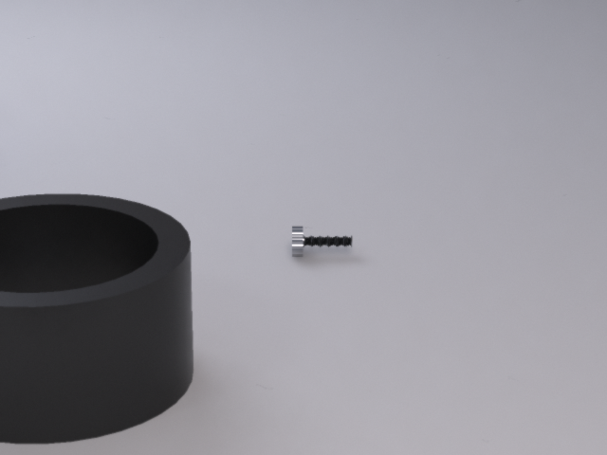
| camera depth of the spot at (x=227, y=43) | 98.2 centimetres. |
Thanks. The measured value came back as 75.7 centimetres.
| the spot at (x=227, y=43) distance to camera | 75.7 centimetres. |
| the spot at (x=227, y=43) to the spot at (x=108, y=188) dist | 17.7 centimetres. |
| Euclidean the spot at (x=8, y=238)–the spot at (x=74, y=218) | 1.9 centimetres. |
